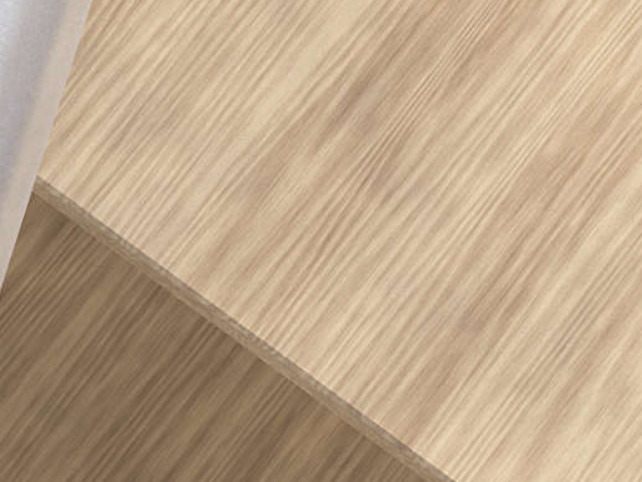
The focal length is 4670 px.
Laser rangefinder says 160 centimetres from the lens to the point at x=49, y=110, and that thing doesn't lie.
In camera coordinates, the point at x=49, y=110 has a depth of 160 centimetres.
